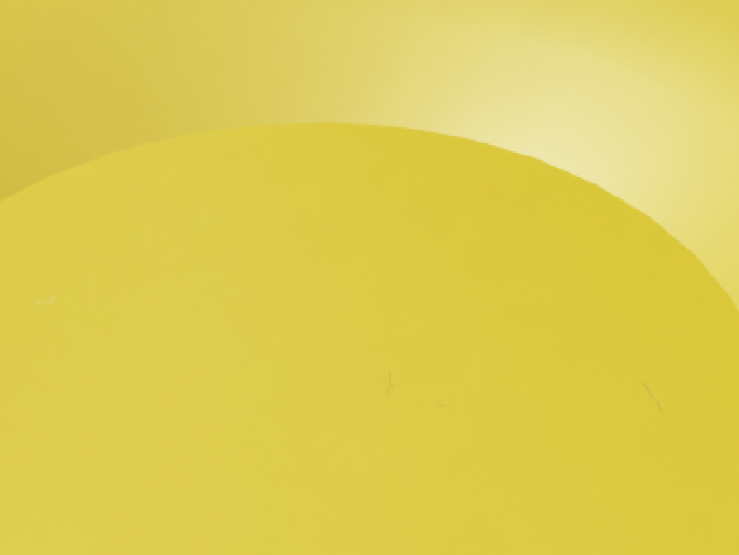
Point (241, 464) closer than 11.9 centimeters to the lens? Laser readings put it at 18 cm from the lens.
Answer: No
